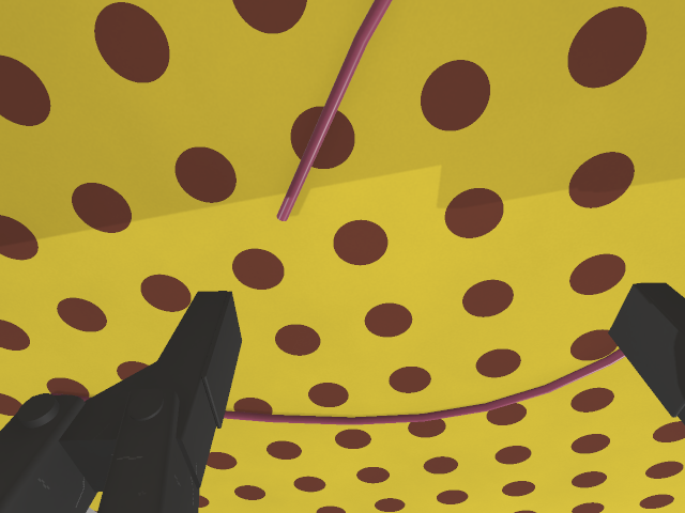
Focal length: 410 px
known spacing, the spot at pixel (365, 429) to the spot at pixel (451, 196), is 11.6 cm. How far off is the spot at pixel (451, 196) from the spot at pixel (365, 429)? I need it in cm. 11.6 cm
